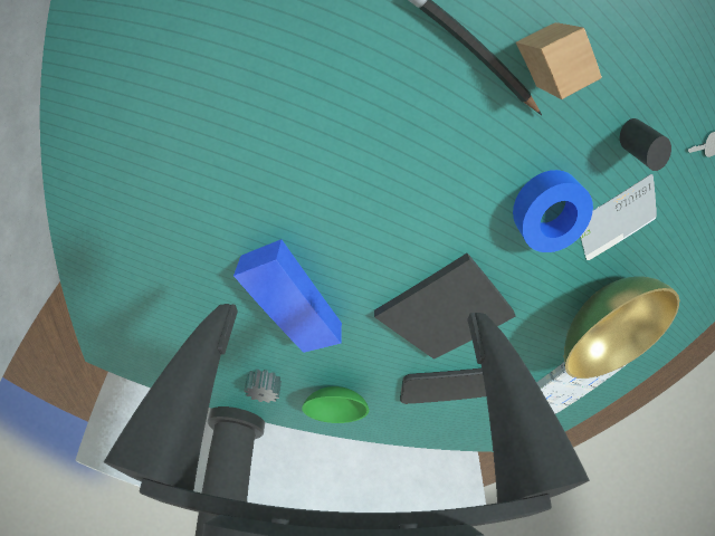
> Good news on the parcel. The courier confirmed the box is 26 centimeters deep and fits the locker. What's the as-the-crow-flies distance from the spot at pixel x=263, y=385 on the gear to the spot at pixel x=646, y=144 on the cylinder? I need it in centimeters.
My estimate is 41 centimeters.
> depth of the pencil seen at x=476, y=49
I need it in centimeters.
15 centimeters or so.
